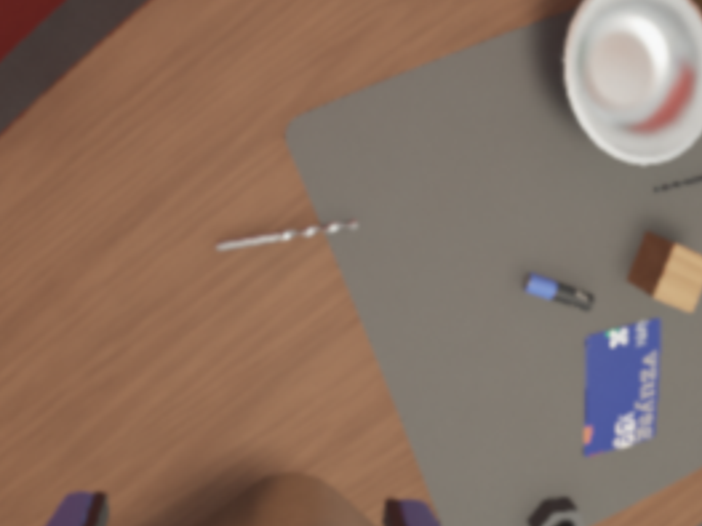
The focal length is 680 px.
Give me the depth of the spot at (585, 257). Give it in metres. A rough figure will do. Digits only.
0.37

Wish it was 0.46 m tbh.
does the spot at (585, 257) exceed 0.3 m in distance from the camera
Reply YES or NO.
YES

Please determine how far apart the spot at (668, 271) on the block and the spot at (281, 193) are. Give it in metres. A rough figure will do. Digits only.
0.21

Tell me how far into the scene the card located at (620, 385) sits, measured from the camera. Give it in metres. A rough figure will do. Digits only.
0.4

